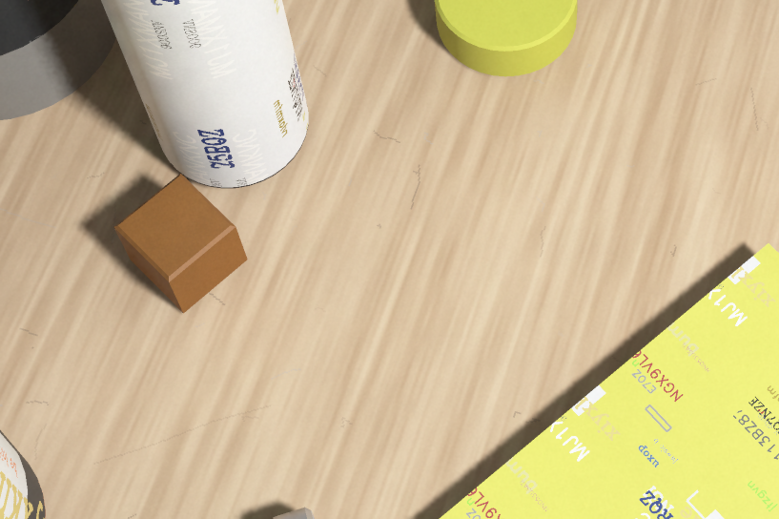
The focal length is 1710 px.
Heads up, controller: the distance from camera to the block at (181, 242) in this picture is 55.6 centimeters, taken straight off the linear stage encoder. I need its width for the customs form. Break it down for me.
Depth = 55.6 cm (as stated)
Endpoints: (144, 273), (219, 210)
Apparent size = sqrt((219 - 144)**2 + (273 - 210)**2) = 98 px
Actual size = depth * apparent size / focal length = 55.6 * 98 / 1710 = 3.2 cm
